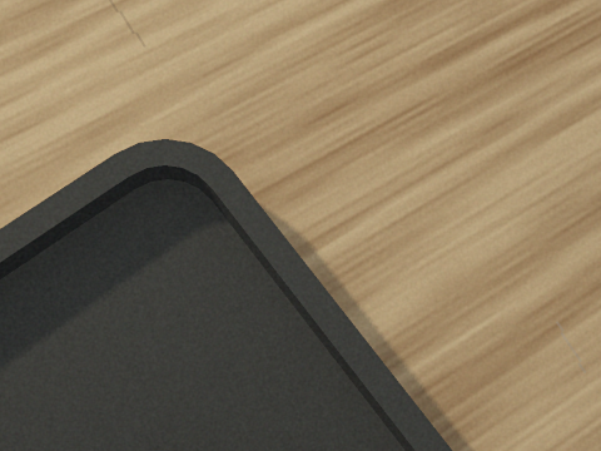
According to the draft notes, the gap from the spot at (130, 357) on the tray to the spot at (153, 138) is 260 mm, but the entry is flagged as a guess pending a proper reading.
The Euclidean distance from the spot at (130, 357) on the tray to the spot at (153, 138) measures 57 mm.
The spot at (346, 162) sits 212 mm from the camera.
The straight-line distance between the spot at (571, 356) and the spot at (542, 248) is 28 mm.
